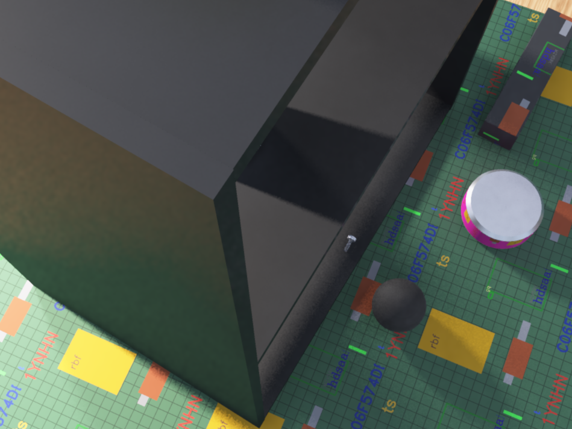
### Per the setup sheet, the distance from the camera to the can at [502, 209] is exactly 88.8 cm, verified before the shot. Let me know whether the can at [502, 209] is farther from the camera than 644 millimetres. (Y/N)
Y

